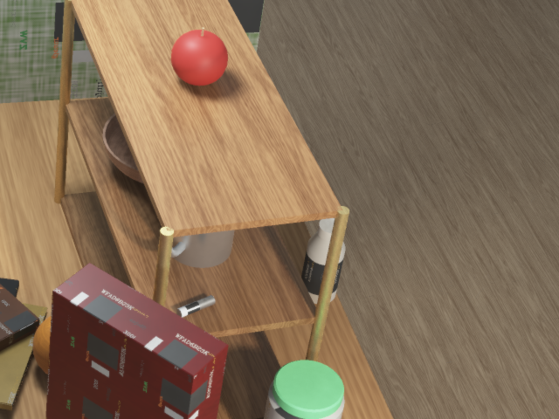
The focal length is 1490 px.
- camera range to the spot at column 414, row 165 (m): 3.24
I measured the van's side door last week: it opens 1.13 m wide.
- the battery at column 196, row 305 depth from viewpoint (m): 1.61
